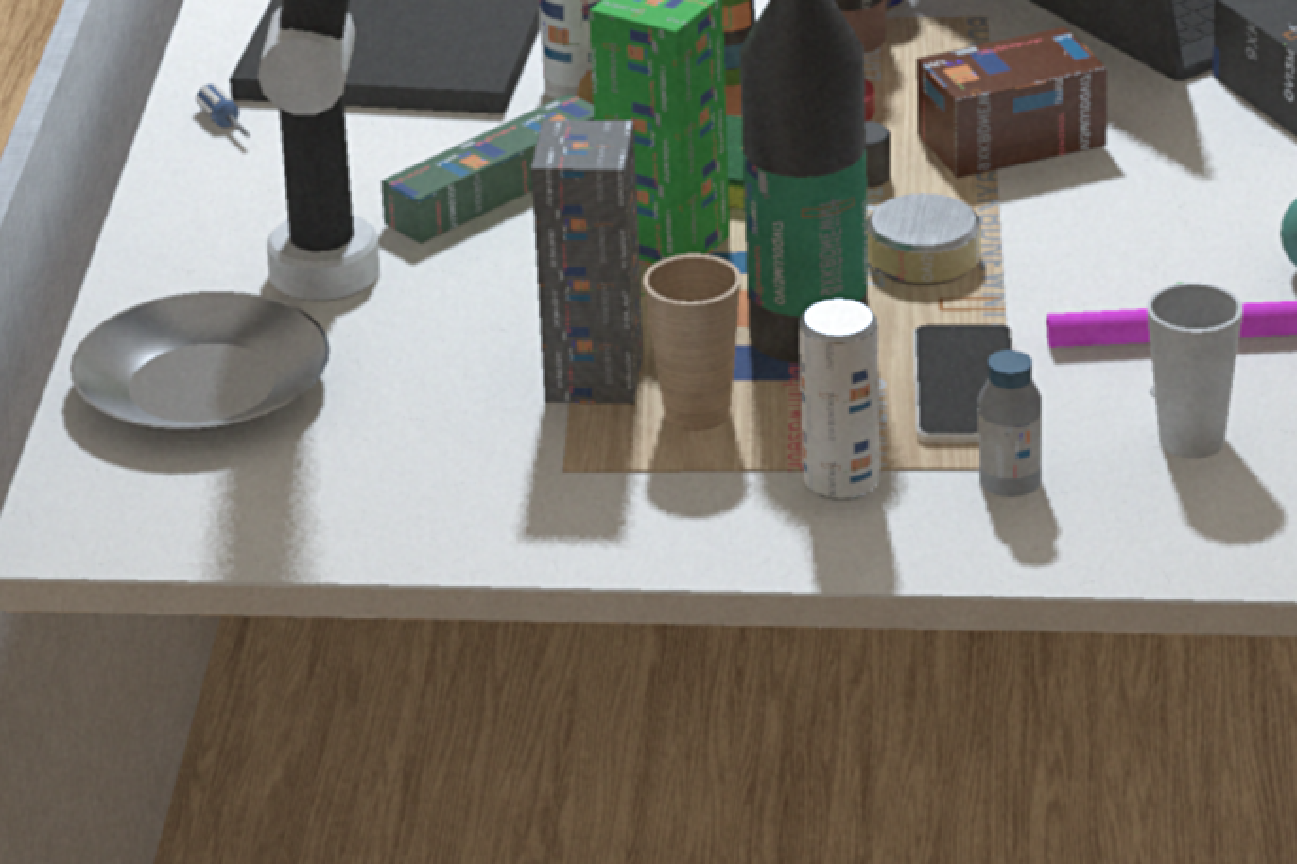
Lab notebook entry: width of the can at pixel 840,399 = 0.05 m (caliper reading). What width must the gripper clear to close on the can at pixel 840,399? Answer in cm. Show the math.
True size ≈ 5.0 cm (given)
There's nothing to calculate: the width is 5.0 cm.
